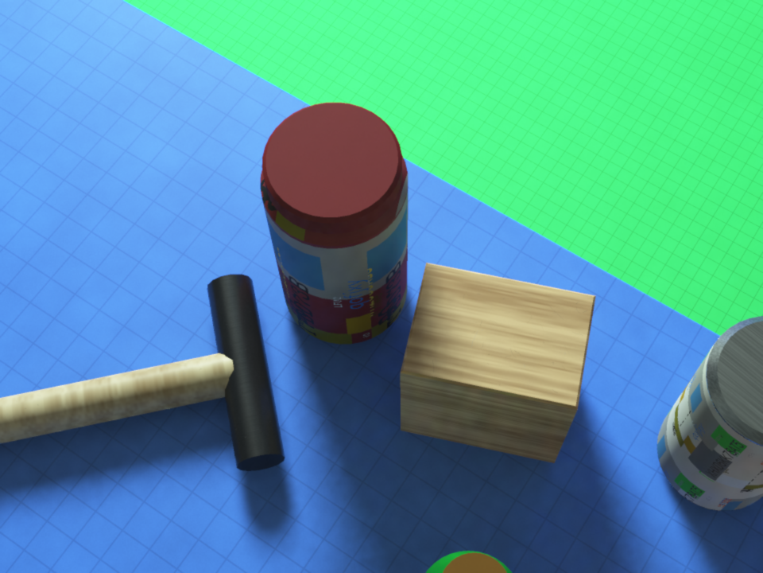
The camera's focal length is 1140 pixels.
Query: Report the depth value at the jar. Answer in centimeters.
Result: 53.2
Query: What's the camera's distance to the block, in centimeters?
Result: 56
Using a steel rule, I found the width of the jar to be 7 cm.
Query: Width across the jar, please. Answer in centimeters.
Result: 7
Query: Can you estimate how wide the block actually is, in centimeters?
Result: 8.7
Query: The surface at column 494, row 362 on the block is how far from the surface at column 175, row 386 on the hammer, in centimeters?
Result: 18.6
